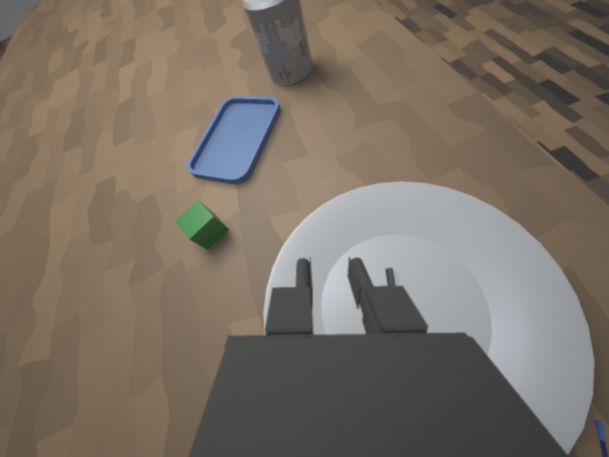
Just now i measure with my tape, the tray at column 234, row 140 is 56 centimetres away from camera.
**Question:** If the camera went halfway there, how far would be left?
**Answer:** 28 centimetres

